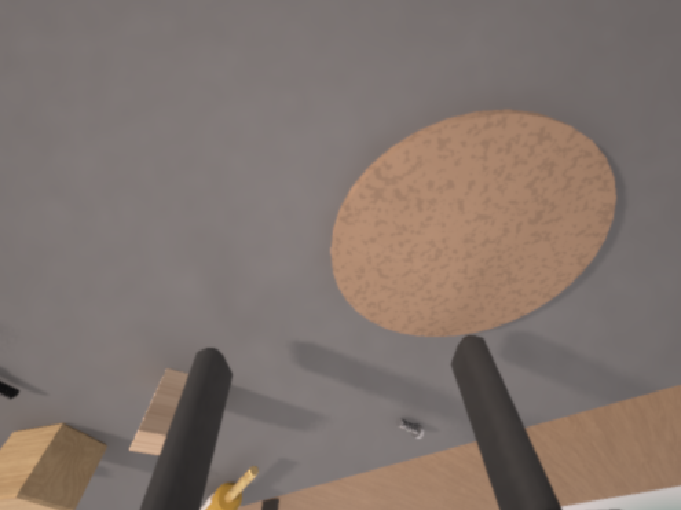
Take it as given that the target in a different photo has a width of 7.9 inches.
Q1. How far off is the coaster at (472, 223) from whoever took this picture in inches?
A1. About 3.7 inches

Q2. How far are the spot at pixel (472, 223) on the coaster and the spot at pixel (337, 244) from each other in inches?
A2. About 1.6 inches

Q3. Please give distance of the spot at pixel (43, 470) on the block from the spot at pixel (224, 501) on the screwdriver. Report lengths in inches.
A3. About 5 inches

